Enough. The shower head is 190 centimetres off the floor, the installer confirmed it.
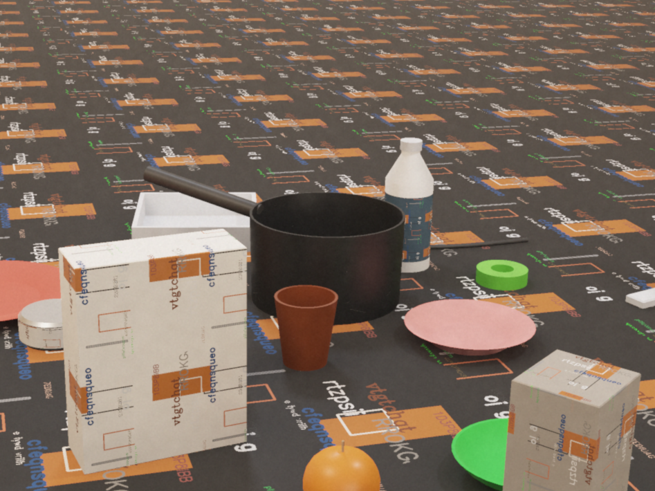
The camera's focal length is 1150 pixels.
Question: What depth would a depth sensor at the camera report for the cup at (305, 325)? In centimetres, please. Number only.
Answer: 126.1

